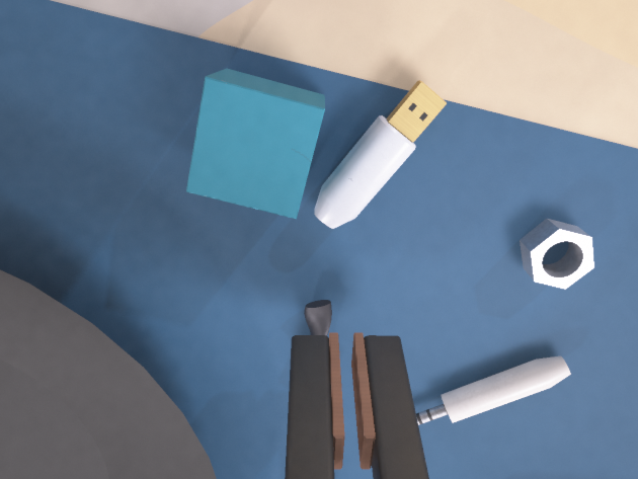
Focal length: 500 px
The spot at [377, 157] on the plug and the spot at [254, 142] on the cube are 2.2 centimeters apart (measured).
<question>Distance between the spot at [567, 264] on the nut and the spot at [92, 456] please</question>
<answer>11.7 centimeters</answer>
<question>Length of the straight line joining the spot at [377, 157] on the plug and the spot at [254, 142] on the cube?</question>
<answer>2.2 centimeters</answer>
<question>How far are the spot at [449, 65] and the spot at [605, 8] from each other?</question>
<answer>2.7 centimeters</answer>
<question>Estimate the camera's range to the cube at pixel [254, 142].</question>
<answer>7.5 centimeters</answer>
